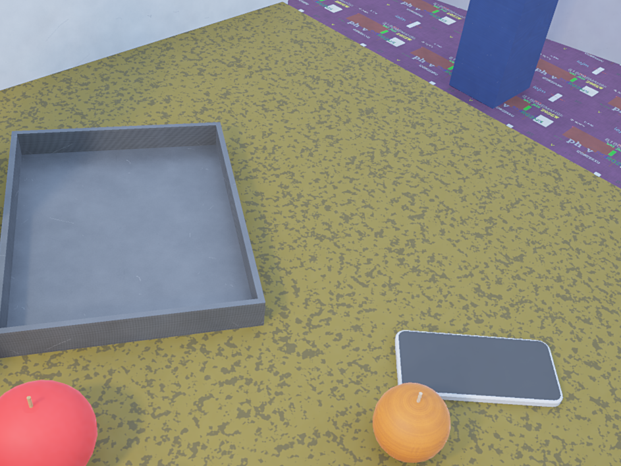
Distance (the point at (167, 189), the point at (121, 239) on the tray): 9 centimetres
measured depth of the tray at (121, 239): 73.1 centimetres
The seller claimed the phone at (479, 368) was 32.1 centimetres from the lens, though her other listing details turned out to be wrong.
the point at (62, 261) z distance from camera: 70.2 centimetres
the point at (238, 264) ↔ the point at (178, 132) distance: 20.7 centimetres
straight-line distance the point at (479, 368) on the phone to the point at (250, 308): 21.2 centimetres
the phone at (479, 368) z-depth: 64.2 centimetres
